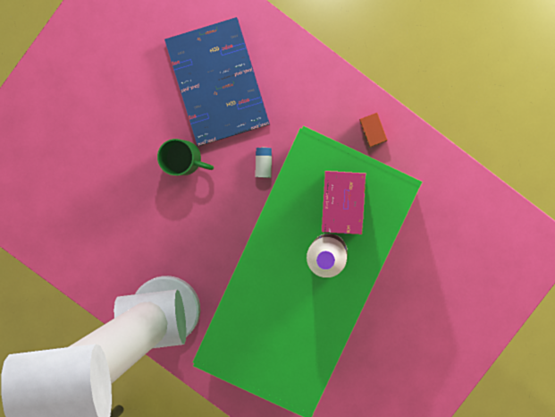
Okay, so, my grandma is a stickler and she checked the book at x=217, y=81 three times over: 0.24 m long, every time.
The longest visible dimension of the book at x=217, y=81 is 0.24 m.
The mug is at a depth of 2.43 m.
